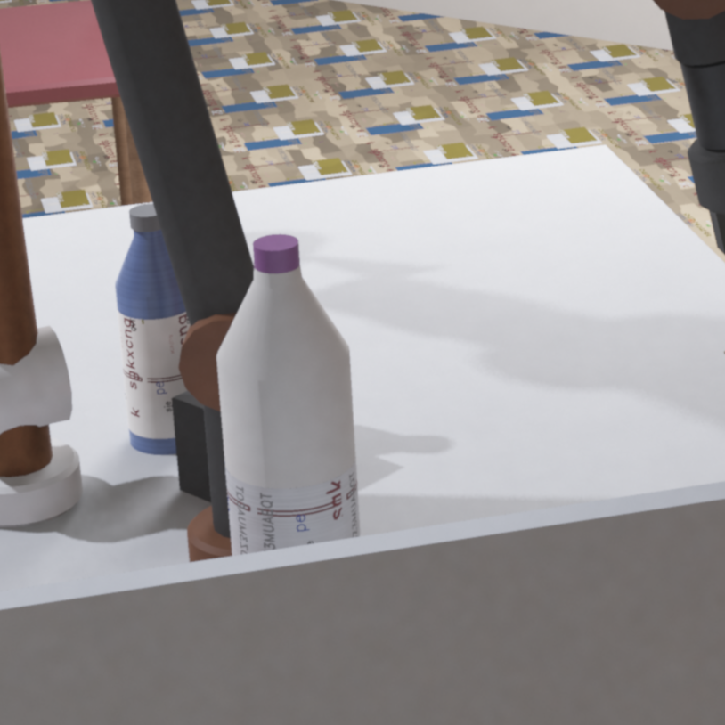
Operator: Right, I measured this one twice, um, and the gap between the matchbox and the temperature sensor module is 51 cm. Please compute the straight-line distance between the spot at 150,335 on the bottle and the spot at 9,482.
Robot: 17 cm
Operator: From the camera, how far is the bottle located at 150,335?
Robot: 202 cm
